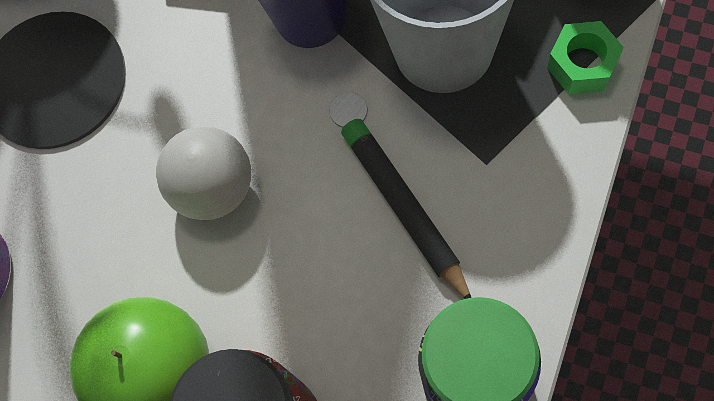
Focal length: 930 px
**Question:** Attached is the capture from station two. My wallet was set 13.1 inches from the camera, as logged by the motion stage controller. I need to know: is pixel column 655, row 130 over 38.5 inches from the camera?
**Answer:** yes

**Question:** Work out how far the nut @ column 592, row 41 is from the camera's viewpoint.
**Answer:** 23 inches

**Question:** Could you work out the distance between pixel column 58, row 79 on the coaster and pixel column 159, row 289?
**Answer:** 6.4 inches

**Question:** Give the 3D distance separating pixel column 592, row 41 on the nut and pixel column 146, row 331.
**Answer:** 12.7 inches

